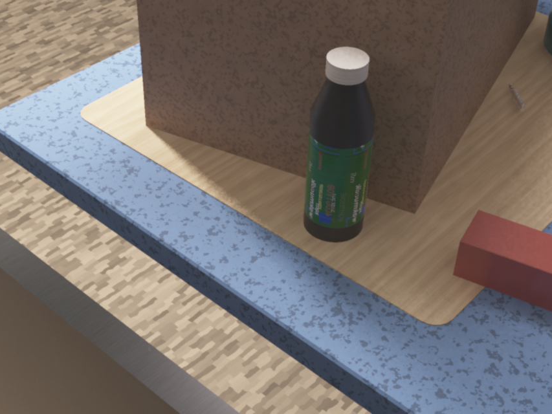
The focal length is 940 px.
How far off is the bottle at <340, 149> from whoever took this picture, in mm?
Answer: about 682 mm
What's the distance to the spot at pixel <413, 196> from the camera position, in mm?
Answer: about 760 mm
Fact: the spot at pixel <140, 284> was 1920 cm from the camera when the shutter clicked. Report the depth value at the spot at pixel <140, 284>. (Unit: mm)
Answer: I think there's been a mix-up: it looks like 1920 mm, not 1920 cm.
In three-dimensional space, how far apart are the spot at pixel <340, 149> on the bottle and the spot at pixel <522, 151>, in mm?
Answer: about 235 mm
